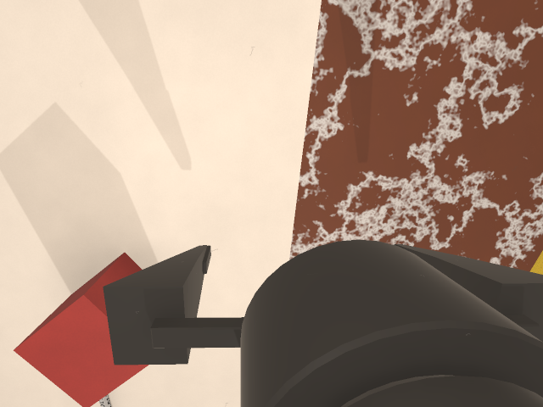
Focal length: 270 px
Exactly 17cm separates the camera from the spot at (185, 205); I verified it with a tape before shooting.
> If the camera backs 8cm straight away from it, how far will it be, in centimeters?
25
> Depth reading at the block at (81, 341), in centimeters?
12.9
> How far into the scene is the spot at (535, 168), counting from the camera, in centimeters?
19.6
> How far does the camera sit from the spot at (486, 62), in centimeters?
17.4
